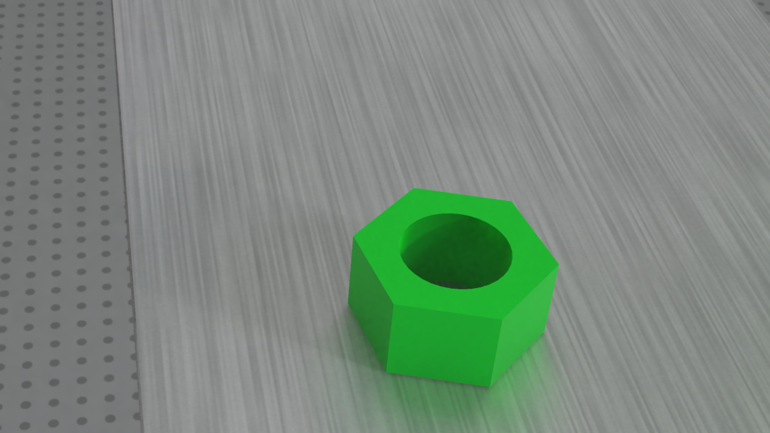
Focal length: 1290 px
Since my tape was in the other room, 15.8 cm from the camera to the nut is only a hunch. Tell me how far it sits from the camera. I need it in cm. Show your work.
True size ≈ 4.4 cm
Opposite edges: (350, 272), (550, 301)
Size in the image = sqrt((550 - 350)^2 + (301 - 272)^2) = 202 px
Depth = focal length * true size / size in the image = 1290 * 4.4 / 202 = 28.1 cm
